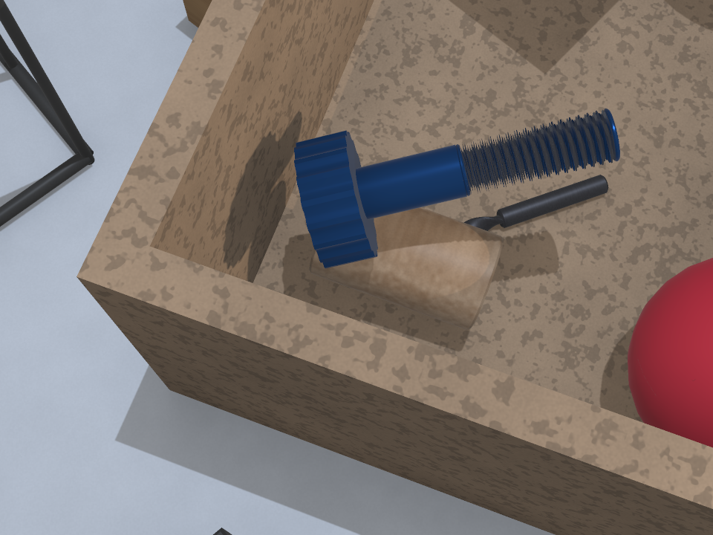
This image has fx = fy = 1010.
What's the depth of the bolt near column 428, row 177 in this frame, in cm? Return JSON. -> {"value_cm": 28.7}
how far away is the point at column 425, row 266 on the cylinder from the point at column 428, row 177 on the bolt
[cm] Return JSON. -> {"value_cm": 3.9}
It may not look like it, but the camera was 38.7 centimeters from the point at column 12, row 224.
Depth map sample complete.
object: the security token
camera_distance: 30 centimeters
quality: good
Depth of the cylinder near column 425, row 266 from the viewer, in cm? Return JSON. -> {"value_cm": 33.7}
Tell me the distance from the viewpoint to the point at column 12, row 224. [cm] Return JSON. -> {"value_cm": 38.7}
